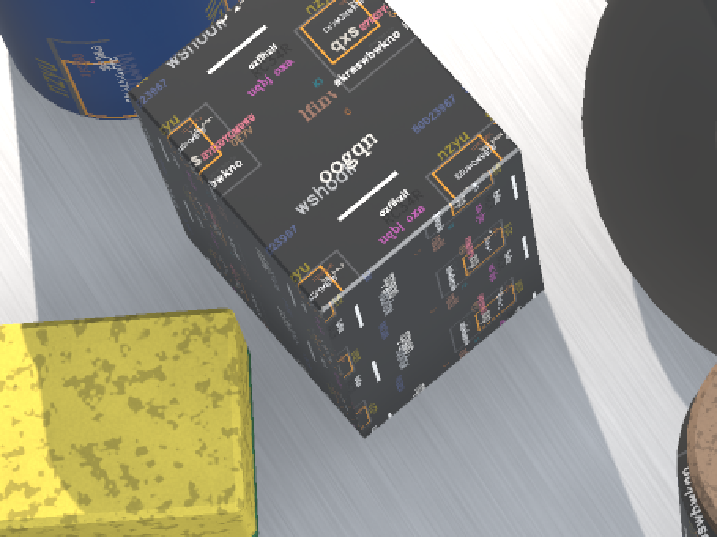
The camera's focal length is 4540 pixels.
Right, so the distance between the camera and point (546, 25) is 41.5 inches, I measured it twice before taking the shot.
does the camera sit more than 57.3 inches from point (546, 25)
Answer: no
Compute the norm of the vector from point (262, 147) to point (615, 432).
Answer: 5.1 inches
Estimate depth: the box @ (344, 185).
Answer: 37 inches
